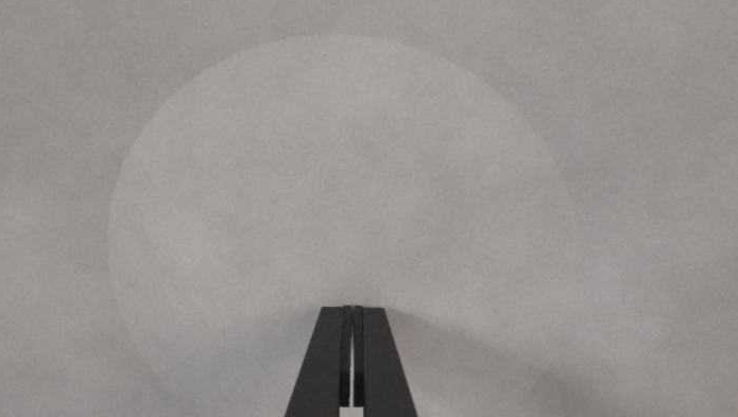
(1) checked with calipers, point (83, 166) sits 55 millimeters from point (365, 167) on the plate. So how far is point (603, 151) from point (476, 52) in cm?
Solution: 2.9
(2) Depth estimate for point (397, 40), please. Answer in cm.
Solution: 9
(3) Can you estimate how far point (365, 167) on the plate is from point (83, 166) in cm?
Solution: 5.5
